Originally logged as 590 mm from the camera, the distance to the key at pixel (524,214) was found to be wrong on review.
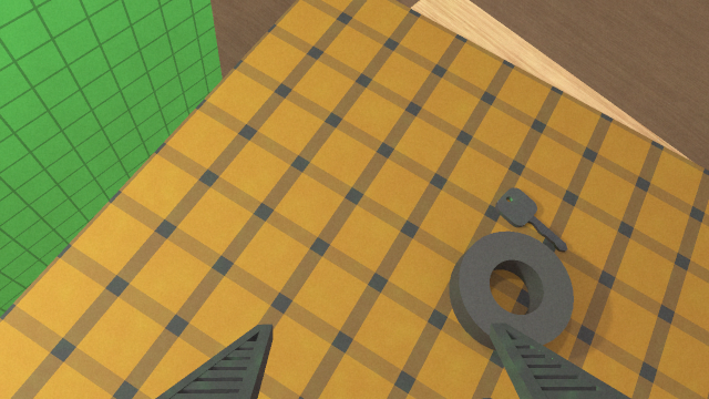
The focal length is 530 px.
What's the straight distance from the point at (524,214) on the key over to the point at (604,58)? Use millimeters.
1452
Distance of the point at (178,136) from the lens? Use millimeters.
336
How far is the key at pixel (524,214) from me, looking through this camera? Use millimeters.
341
